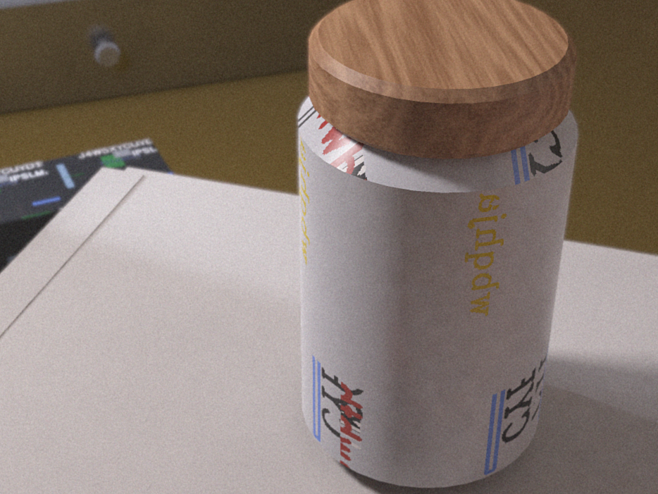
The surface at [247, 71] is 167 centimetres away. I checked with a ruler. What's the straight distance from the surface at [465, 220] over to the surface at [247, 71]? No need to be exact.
144 centimetres
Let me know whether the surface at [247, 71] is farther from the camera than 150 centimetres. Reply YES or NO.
YES
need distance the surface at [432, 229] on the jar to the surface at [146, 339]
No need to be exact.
15 centimetres
